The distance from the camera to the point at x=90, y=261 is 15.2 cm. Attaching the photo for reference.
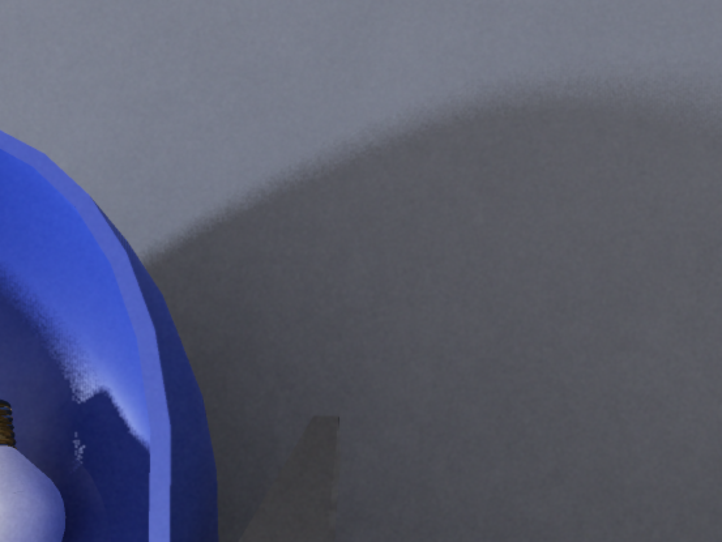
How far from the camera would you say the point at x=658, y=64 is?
Approximately 17.4 cm.

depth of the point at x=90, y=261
15.2 cm.

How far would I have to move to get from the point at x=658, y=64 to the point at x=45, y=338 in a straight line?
Approximately 16.4 cm.

